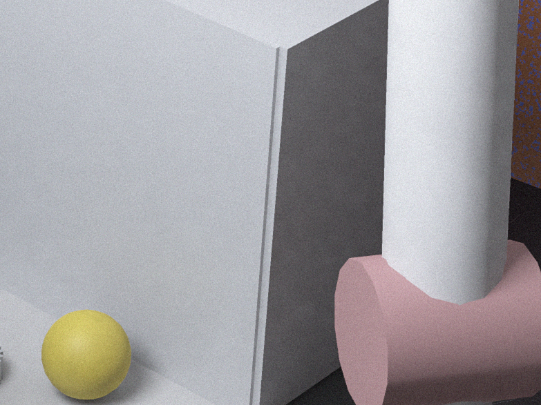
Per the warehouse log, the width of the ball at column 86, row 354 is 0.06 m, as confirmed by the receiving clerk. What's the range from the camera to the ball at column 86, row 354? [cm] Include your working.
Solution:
Real size = 6.0 cm (your figure)
Endpoints: (41, 354), (130, 354)
Size in the image = 130 - 41 = 89 px
Focal length ≈ 2430 px
Depth = focal length × real size / size in the image = 2430 × 6.0 / 89 = 163.8 cm
